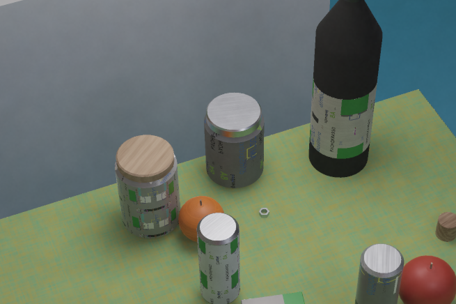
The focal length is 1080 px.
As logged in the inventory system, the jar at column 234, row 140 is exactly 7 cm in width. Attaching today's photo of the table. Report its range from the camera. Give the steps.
Actual size = 7.0 cm (given)
Opposite edges: (205, 140), (263, 140)
Apparent size = 263 − 205 = 58 px
Depth = focal length × actual size / apparent size = 1080 × 7.0 / 58 = 130.3 cm
